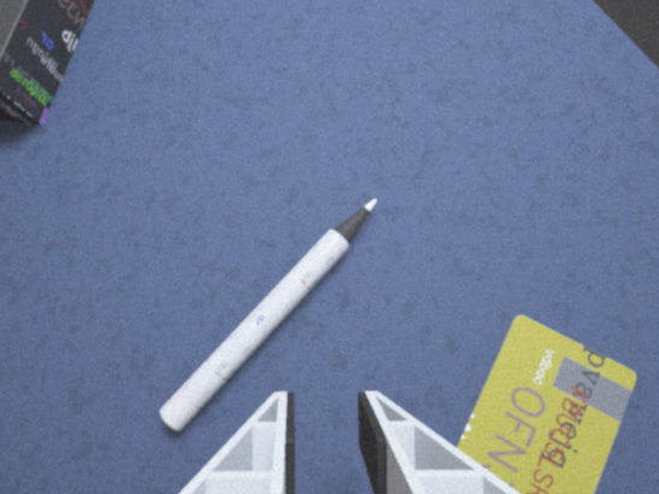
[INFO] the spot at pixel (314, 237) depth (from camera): 230 millimeters.
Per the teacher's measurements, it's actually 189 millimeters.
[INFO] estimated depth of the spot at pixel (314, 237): 189 millimeters.
